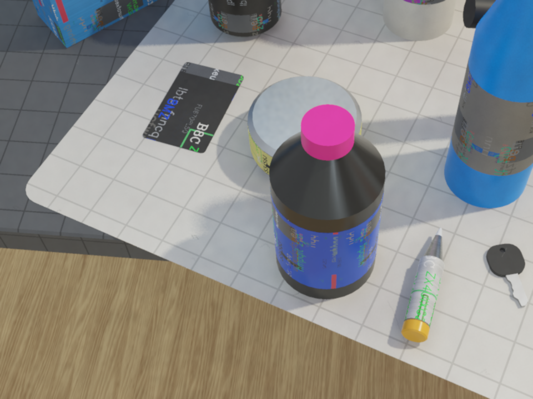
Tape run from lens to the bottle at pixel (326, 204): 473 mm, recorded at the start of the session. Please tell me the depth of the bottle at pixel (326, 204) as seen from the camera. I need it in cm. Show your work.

Depth = 47.3 cm, as given
There's nothing to calculate: the depth is 47.3 cm.
